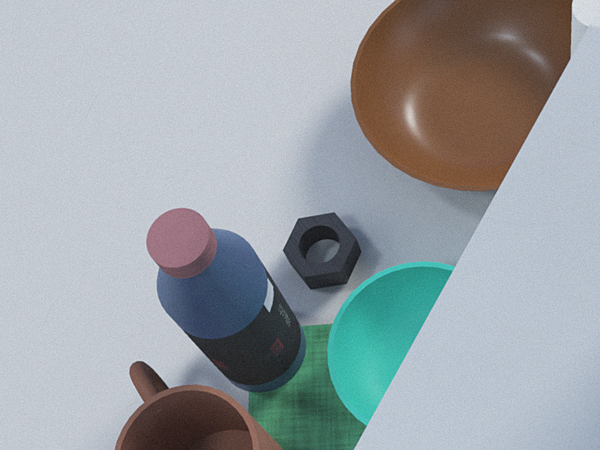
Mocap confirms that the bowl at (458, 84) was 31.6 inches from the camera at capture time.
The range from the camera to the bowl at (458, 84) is 31.6 inches.
